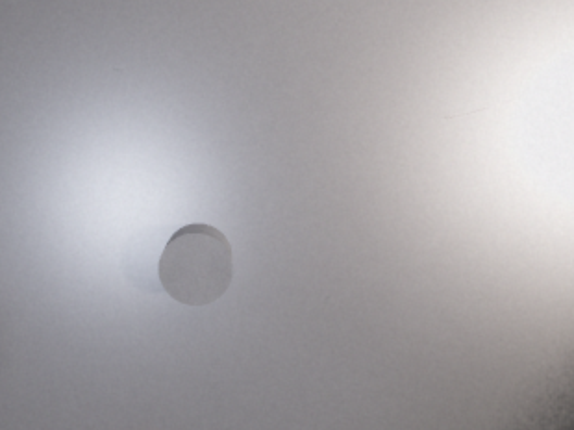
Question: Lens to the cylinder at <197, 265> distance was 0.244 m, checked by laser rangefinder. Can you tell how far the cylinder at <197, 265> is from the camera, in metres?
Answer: 0.244 m

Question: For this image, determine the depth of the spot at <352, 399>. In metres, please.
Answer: 0.286 m

